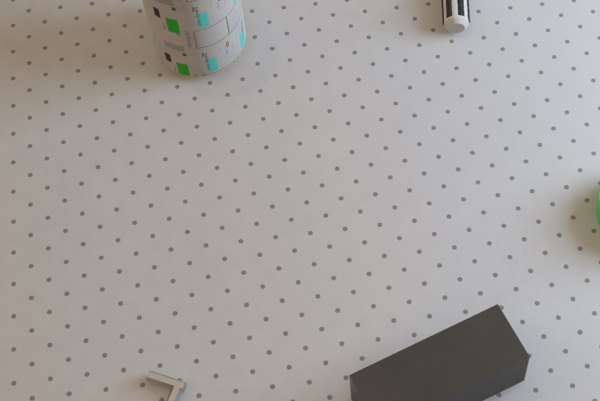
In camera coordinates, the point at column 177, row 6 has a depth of 900 millimetres.
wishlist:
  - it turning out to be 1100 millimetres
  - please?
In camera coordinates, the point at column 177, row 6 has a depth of 900 millimetres.
